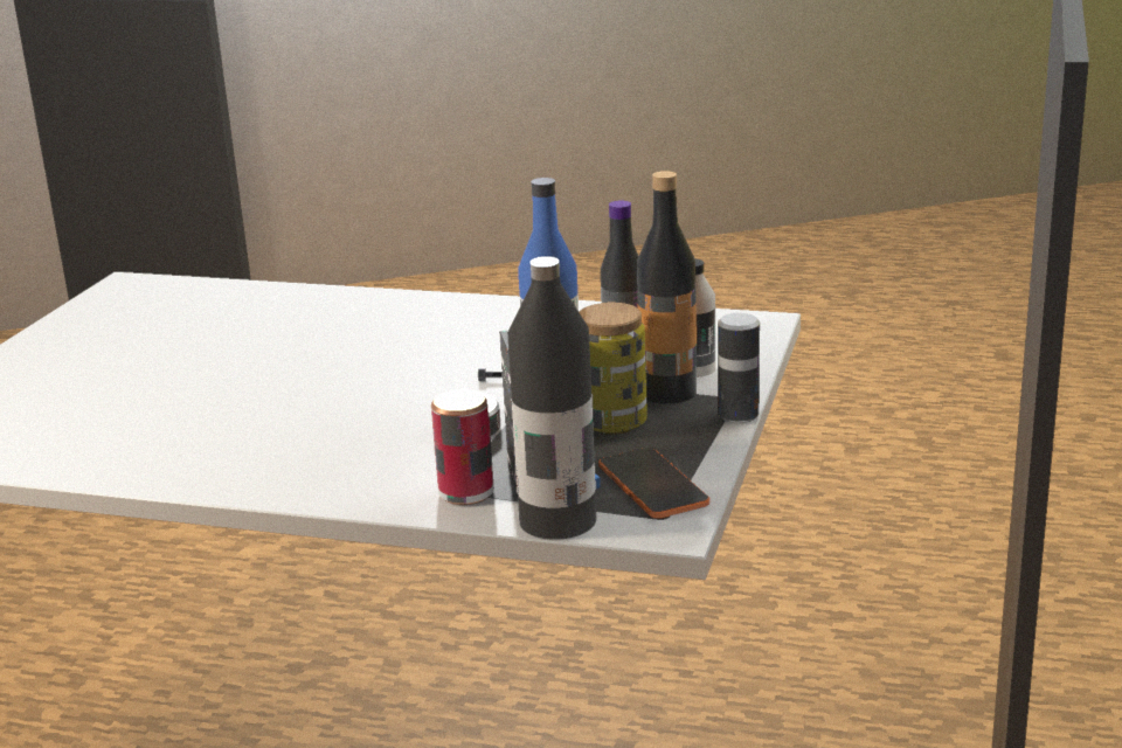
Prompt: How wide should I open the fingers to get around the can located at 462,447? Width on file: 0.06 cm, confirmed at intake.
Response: That 0.06 cm doesn't fit this picture. I'd estimate 0.06m.

